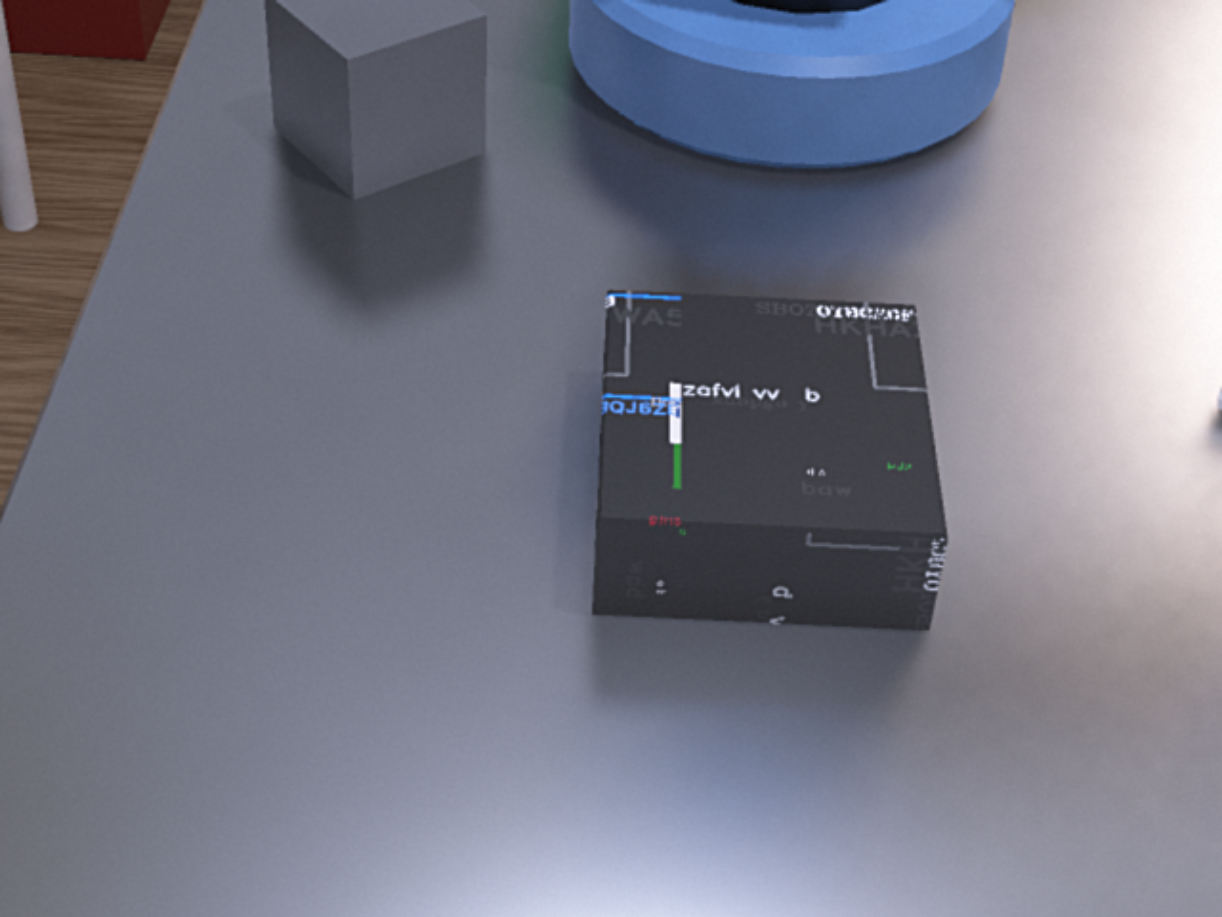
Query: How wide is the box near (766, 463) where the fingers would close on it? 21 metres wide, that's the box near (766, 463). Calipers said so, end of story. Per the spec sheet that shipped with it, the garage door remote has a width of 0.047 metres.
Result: That 21 metres doesn't fit this picture. I'd estimate 0.071 metres.
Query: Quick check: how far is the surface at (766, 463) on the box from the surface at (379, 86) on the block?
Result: 0.168 metres
